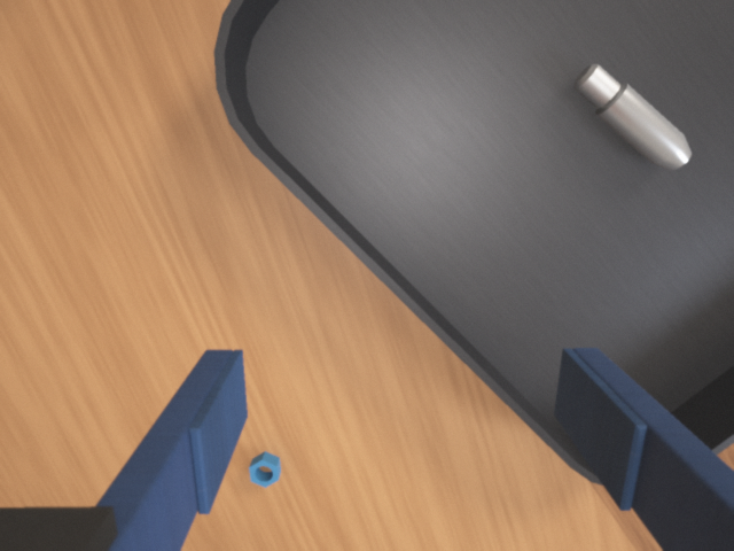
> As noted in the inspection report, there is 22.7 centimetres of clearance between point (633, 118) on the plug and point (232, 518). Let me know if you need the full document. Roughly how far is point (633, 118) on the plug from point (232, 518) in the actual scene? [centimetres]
From what you told me, 22.7 cm.
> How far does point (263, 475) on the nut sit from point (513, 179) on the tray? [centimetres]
Straight line: 16 cm.
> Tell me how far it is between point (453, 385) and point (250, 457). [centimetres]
Straight line: 9.3 cm.
